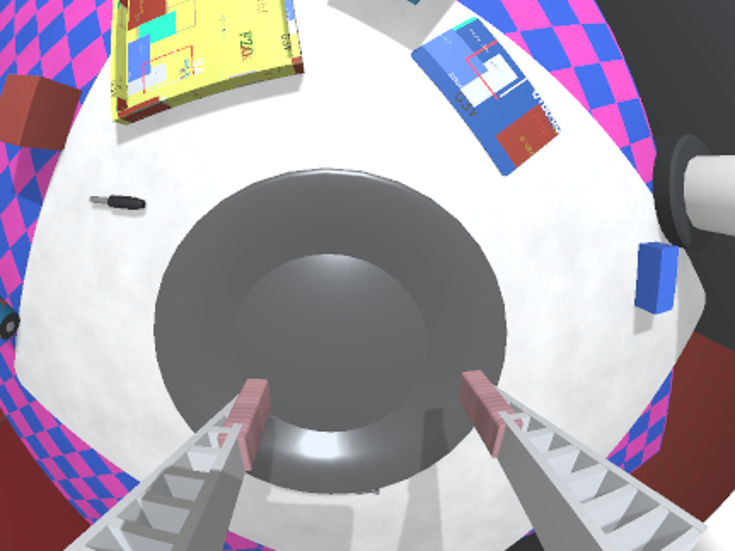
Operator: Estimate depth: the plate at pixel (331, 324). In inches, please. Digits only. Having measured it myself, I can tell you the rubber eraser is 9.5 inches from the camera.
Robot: 7.1
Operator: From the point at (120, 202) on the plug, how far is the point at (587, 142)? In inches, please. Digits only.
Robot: 11.2
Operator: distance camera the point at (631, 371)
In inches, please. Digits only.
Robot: 8.4
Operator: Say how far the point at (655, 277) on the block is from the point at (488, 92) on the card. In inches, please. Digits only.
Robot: 6.5
